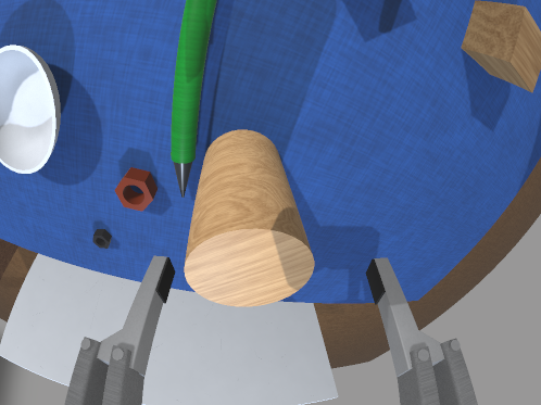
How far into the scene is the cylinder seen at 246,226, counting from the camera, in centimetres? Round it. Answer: 8 cm
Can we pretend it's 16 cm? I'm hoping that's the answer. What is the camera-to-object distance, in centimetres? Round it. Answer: 8 cm
